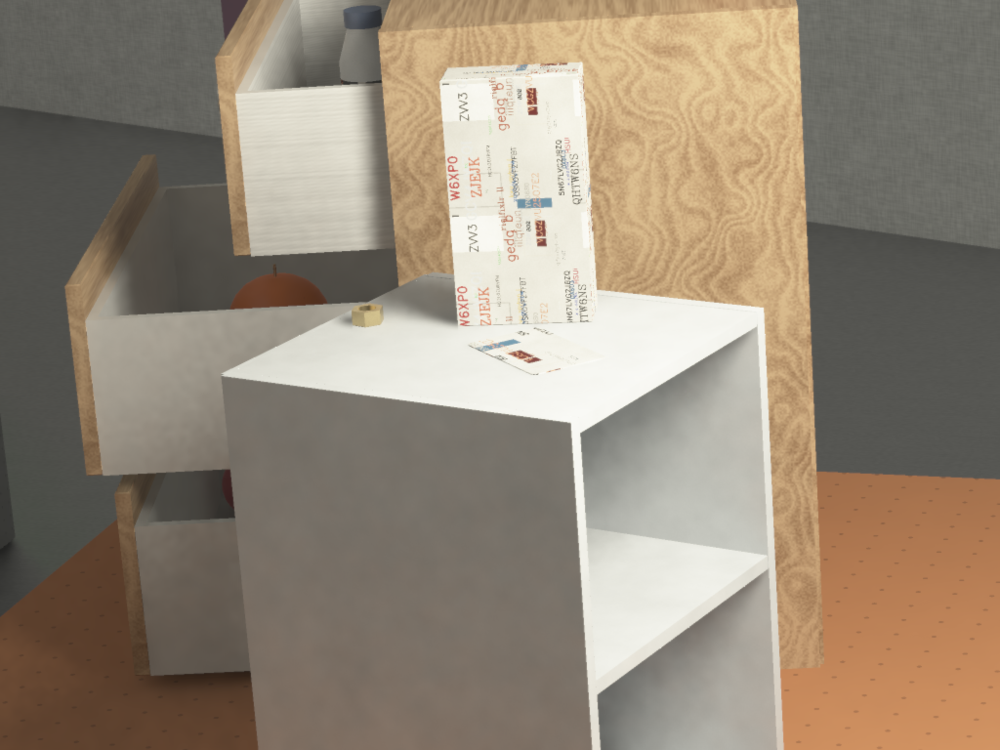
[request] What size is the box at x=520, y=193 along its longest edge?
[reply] 0.17 m.
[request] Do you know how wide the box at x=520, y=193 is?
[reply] 0.09 m.
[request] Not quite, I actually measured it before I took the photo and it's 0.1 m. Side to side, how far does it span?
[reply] 0.1 m.
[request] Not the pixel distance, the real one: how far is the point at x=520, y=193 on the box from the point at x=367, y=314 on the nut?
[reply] 0.15 m.
